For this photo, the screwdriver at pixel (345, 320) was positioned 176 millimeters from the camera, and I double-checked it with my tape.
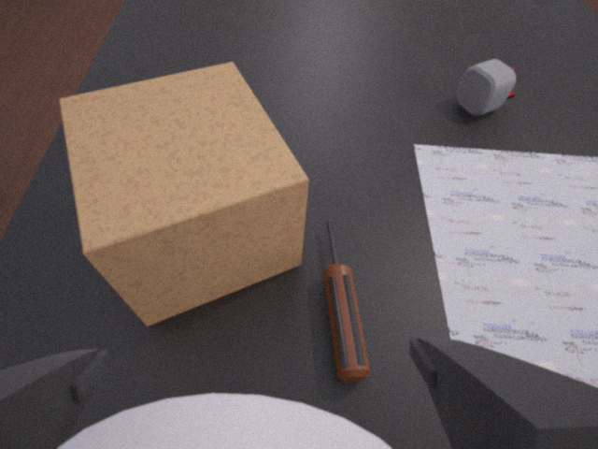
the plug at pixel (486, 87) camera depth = 277 millimeters.
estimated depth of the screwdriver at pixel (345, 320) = 176 millimeters.
